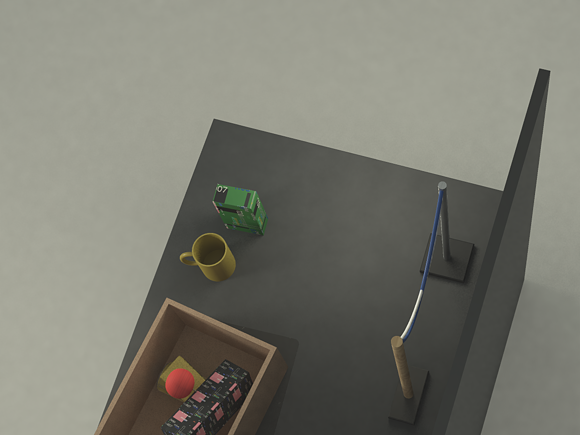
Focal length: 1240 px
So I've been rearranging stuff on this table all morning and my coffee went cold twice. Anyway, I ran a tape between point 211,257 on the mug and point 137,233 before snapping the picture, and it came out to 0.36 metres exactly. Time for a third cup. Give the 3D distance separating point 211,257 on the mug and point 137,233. 0.36 metres
